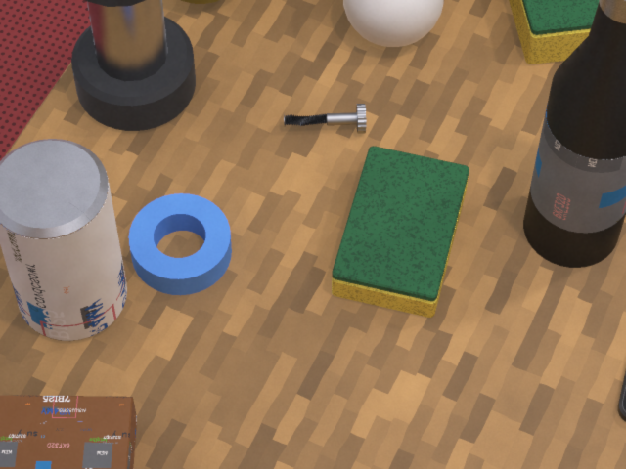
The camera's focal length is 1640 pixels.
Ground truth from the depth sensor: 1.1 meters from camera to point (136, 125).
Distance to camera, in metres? 1.1 meters
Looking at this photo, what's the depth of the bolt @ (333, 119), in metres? 1.1 meters
